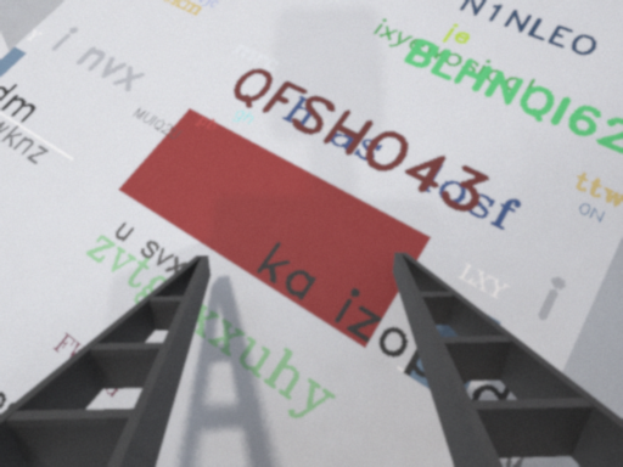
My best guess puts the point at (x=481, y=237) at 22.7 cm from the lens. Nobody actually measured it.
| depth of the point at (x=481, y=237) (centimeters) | 11.9 |
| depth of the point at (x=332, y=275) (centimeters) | 11.8 |
